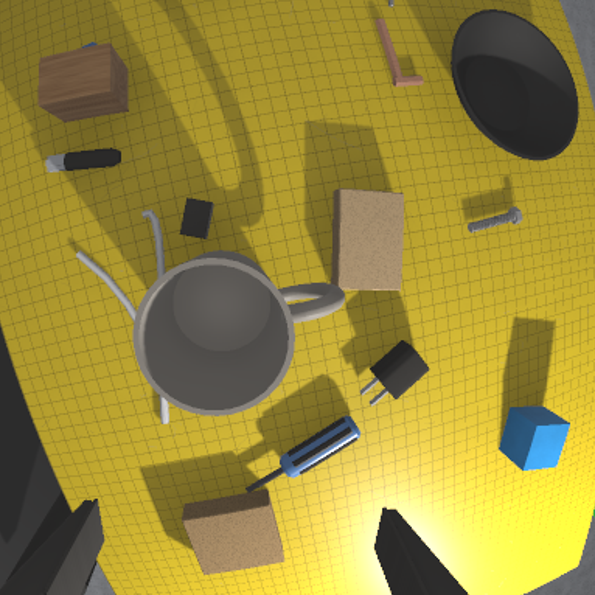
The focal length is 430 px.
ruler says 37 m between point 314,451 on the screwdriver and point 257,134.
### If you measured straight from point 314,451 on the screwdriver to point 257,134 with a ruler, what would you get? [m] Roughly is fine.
37 m can't be right. It looks like about 0.24 m.

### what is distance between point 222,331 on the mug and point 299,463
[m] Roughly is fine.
~0.12 m

